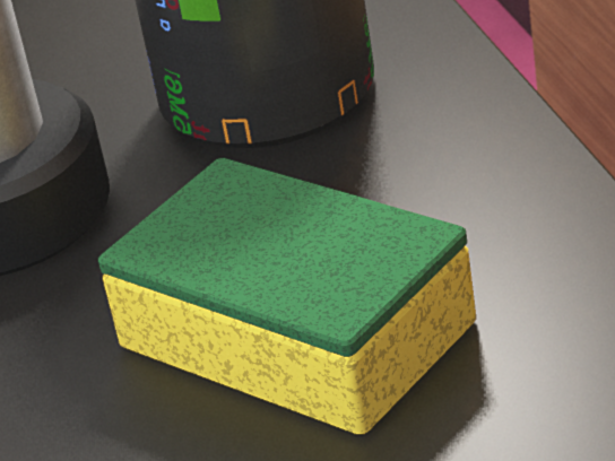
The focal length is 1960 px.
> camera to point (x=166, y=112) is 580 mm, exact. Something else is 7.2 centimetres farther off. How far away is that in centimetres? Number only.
65.2
